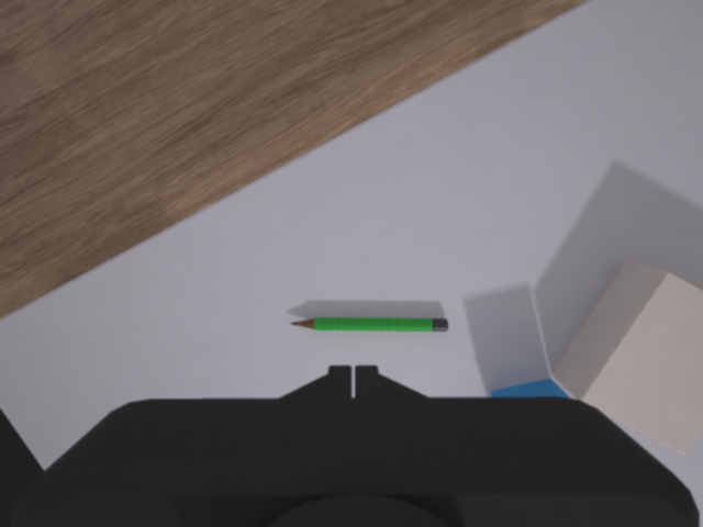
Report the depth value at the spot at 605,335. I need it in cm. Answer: Roughly 25.7 cm.
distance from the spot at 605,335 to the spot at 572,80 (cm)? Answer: 16.3 cm
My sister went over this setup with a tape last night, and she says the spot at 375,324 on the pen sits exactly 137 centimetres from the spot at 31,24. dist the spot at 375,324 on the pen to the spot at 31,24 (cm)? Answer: That's given as 137 cm.
